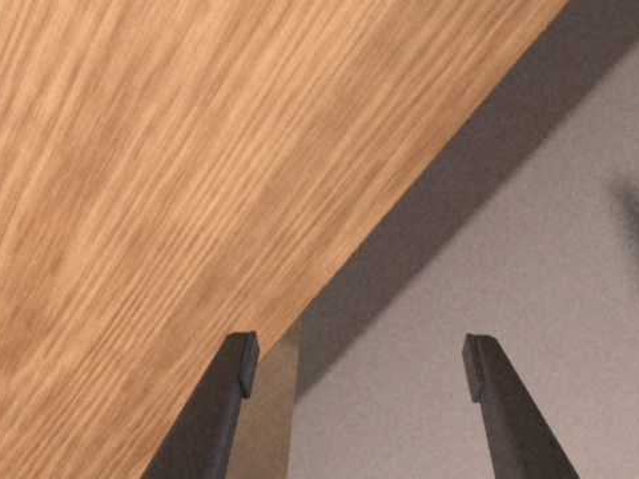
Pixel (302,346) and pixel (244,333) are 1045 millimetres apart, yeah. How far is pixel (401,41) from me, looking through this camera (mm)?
339 millimetres
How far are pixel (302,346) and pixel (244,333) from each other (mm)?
1045 millimetres
